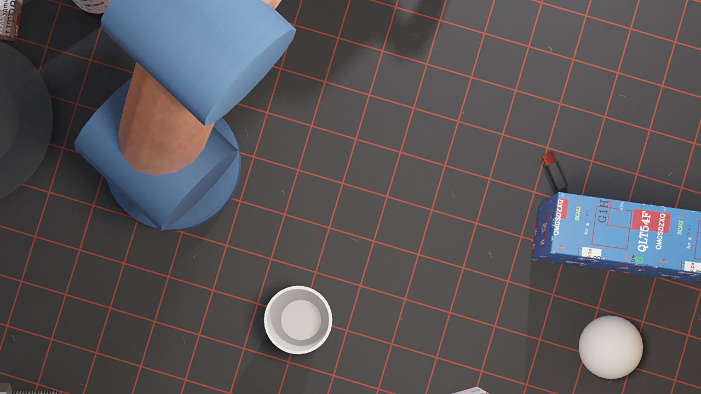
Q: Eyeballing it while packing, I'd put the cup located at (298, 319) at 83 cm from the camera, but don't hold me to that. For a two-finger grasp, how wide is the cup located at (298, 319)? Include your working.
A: Distance ≈ 177.5 cm
Endpoints: (264, 320), (331, 320)
Span in pixels = 331 - 264 = 67 px
Focal length ≈ 1720 px
Real span = distance × span in pixels / focal length = 177.5 × 67 / 1720 = 6.9 cm
